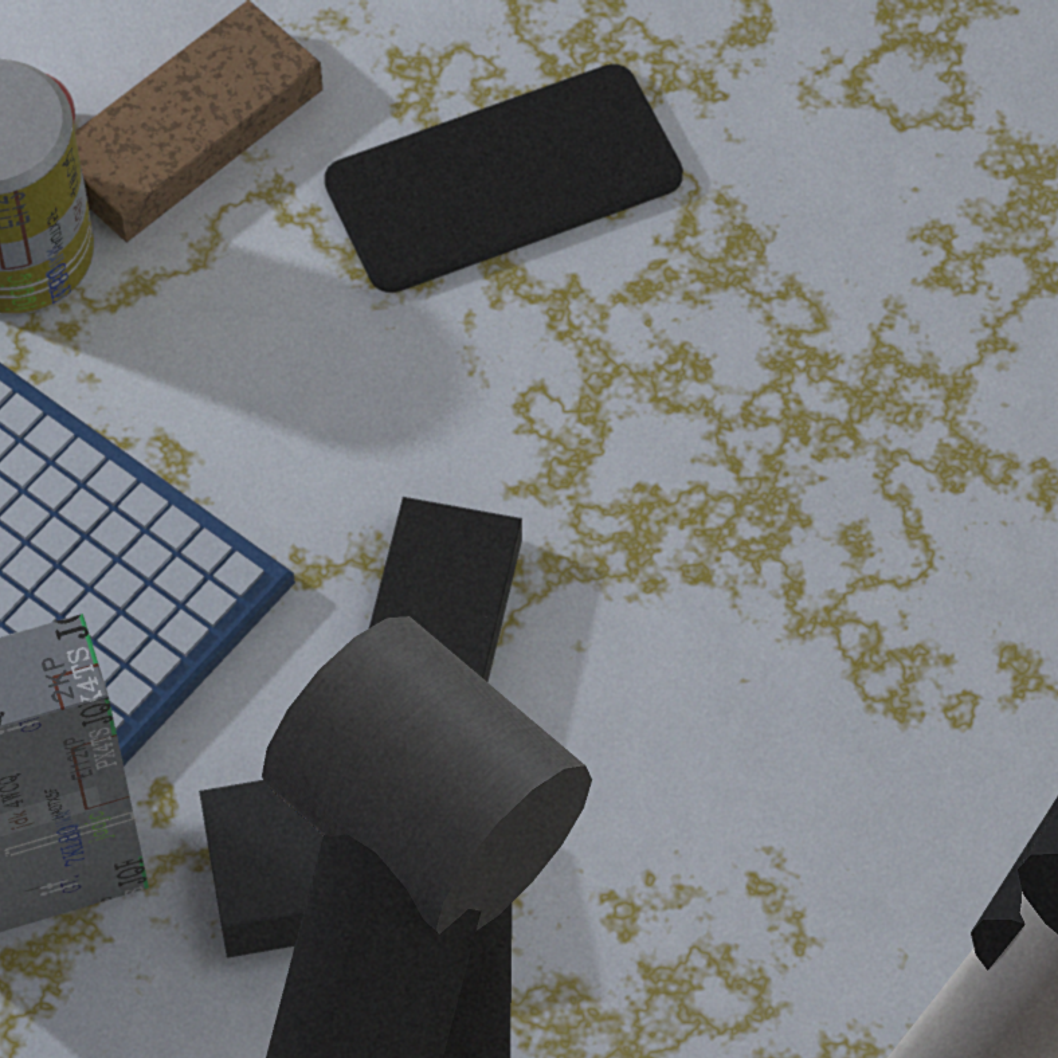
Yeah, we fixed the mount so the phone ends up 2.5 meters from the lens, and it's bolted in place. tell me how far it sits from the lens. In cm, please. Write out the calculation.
Distance ≈ 250.0 cm (as stated)
So the depth is 250.0 cm.
